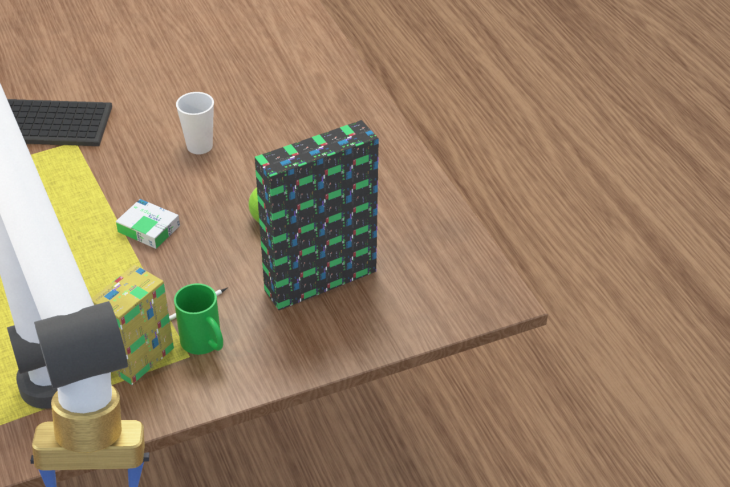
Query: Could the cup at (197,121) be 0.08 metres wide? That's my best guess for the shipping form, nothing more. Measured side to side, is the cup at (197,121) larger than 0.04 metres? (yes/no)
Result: yes
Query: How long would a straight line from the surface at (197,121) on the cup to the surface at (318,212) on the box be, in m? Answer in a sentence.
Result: It's about 0.46 metres.
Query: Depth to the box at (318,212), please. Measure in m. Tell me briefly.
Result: 1.99 metres or so.
